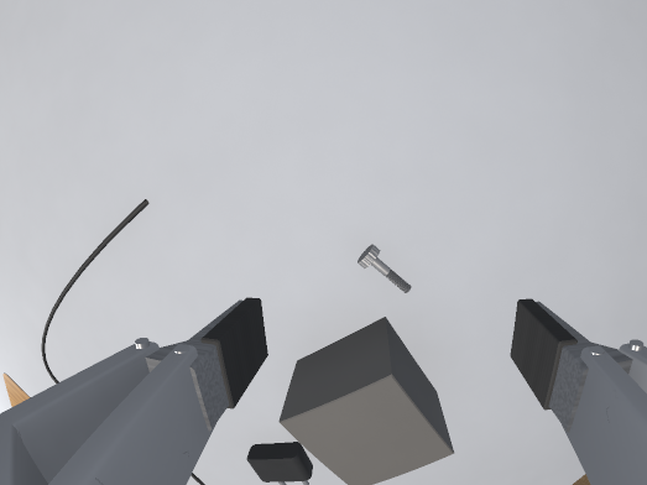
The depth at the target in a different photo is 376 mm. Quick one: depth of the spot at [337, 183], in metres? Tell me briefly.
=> Close to 0.165 m.
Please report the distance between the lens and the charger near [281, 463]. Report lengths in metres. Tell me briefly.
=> Approximately 0.199 m.
